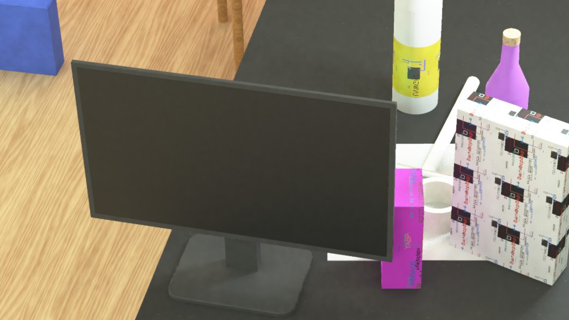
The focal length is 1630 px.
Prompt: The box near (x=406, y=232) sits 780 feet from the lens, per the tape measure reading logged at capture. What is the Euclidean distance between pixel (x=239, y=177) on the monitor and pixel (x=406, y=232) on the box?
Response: approx. 1 foot

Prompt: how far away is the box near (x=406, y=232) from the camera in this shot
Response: I think there's been a mix-up: it looks like 9 feet, not 780 feet.

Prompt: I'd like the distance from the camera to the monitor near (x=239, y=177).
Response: approx. 9 feet

